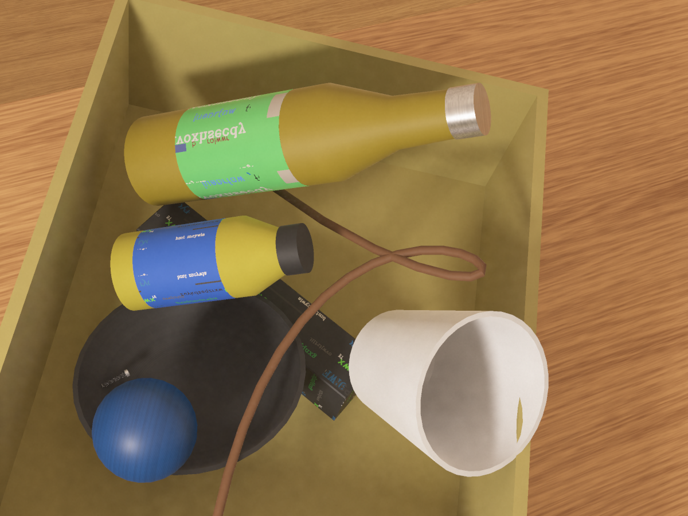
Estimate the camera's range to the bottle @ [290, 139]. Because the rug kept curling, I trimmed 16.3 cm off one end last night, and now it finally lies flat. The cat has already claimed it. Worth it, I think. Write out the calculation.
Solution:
Physical span: about 23.6 cm
Edge pixels: (124, 161), (490, 110)
Apparent span = sqrt((490 - 124)^2 + (161 - 110)^2) = 370 px
Focal length: about 1000 px
Distance from the camera = focal length * physical span / apparent span = 1000 * 23.6 / 370 = 63.8 cm
